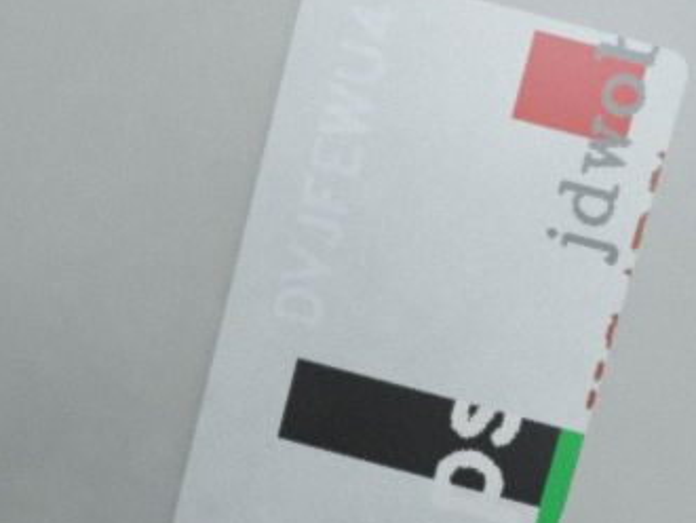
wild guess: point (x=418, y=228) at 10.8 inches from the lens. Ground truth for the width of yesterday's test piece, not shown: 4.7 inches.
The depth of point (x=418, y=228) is 4.6 inches.
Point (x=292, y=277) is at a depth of 4.8 inches.
